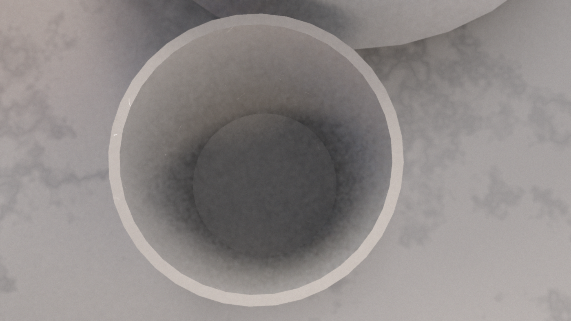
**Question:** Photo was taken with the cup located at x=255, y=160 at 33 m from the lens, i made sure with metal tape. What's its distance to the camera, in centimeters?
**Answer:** That 33 m doesn't fit this picture. I'd estimate 32.8 cm.

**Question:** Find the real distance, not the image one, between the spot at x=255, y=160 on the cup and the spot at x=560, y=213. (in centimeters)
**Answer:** Approx. 10.6 cm

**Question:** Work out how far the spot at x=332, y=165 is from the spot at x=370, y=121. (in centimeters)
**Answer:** Approx. 5.9 cm

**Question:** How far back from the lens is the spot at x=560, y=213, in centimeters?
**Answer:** Approx. 32.8 cm

